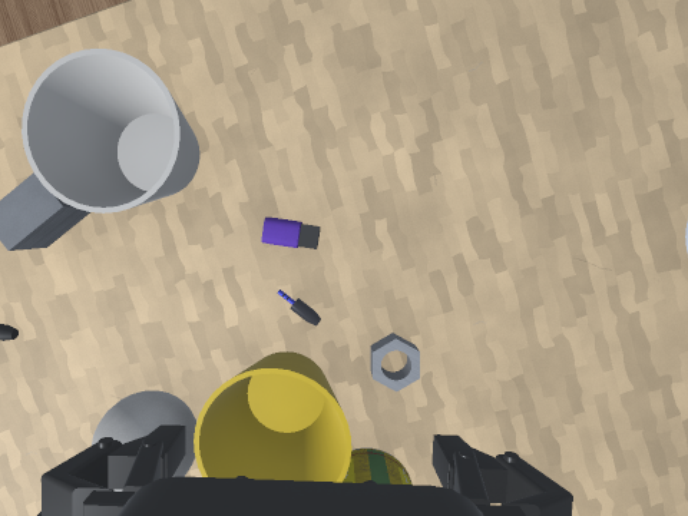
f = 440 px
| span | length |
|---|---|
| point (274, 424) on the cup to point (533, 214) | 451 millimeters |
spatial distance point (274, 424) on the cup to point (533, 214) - 451 millimeters
